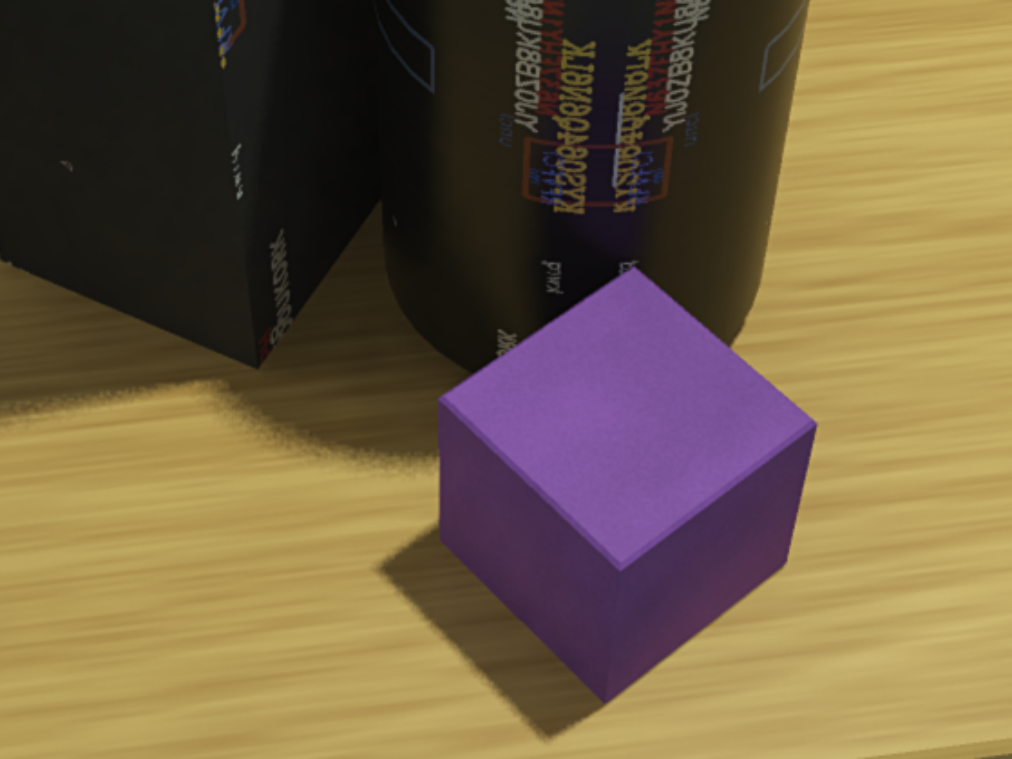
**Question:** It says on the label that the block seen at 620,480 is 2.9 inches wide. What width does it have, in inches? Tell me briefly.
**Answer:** Based on your figure, 2.9 inches.

